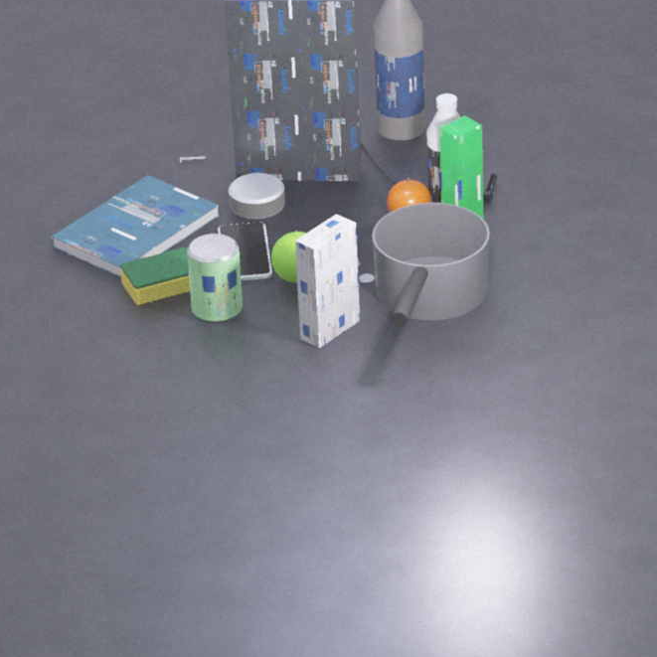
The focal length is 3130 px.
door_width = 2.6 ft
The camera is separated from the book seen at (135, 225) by 15.5 ft.
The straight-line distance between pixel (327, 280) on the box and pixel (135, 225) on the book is 1.4 ft.
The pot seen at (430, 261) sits 15.2 ft from the camera.
